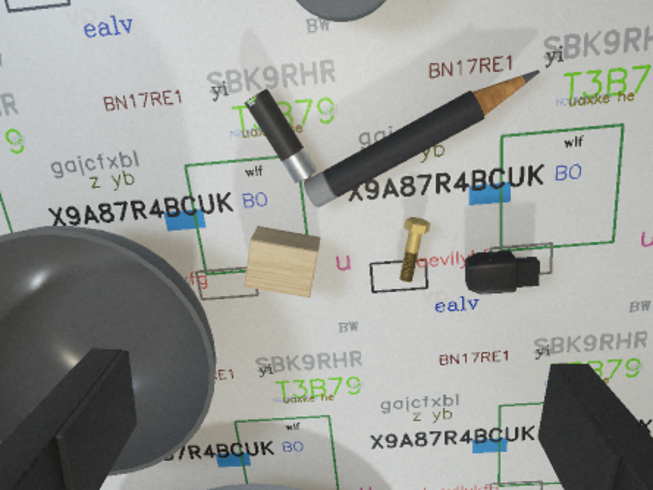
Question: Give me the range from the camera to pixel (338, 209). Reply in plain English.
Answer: Depth: 11.5 inches.

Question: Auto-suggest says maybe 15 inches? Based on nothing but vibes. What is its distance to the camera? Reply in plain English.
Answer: I'd say 11.5 inches.

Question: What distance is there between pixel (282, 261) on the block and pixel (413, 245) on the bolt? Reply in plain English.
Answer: My estimate is 2.9 inches.

